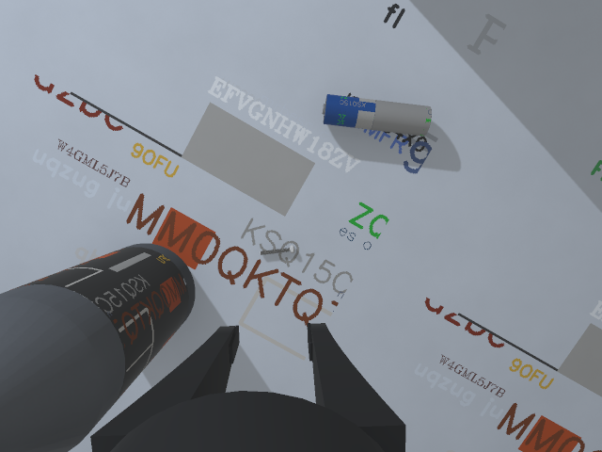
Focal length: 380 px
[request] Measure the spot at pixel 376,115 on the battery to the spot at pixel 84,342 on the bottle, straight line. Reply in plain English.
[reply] ~191 mm
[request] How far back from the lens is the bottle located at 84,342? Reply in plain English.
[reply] 141 mm.
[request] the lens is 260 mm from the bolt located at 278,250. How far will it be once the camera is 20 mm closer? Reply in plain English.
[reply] That would be 240 mm.
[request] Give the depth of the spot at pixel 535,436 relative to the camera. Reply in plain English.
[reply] The camera is 278 mm from the spot at pixel 535,436.
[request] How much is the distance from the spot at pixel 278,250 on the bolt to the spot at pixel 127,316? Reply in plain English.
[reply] Straight line: 111 mm.
